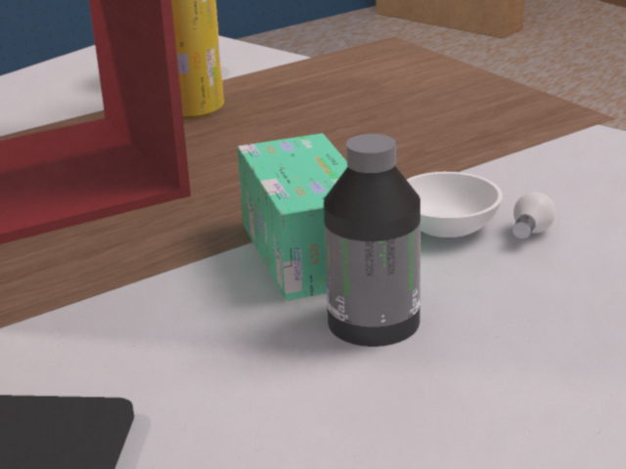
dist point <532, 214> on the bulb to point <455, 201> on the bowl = 2.9 inches
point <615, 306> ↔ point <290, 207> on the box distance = 8.9 inches
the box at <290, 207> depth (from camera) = 28.3 inches
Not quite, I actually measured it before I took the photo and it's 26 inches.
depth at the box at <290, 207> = 26 inches
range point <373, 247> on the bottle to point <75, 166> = 13.7 inches
